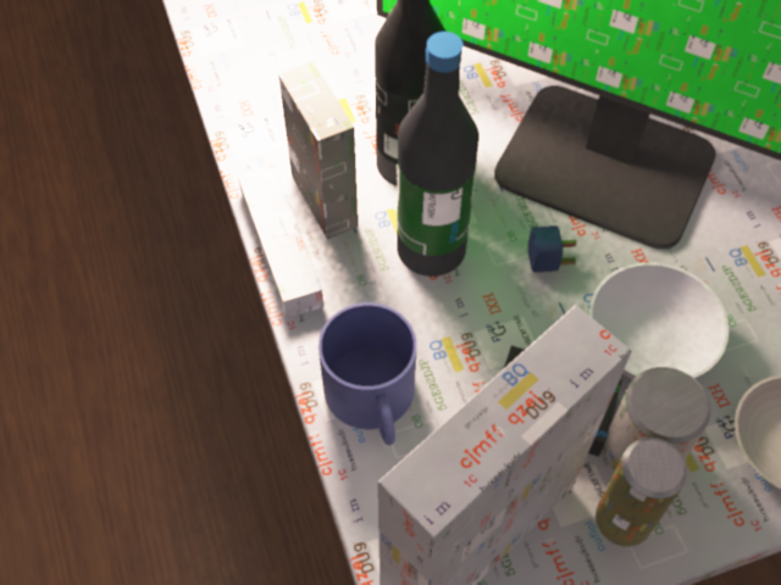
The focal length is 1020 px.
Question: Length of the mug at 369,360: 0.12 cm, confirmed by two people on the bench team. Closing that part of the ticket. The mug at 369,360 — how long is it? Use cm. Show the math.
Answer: 0.12 cm can't be right, so I'll go by the picture.
Distance: about 97.4 cm
Opposite edges: (367, 302), (367, 428)
Size in pixels = 428 - 302 = 126 px
Real size = distance * size in pixels / focal length = 97.4 * 126 / 1020 = 12.0 cm
